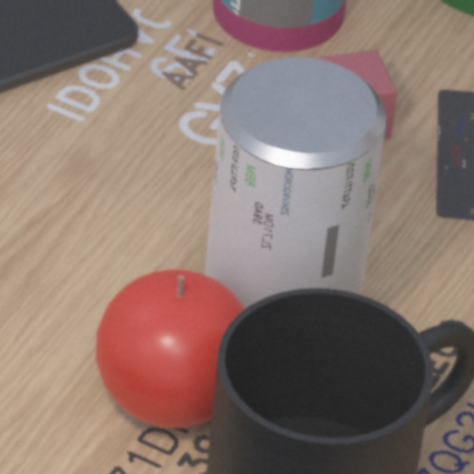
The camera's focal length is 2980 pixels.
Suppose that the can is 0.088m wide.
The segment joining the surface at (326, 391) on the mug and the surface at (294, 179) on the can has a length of 0.134m.
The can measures 0.088m across.
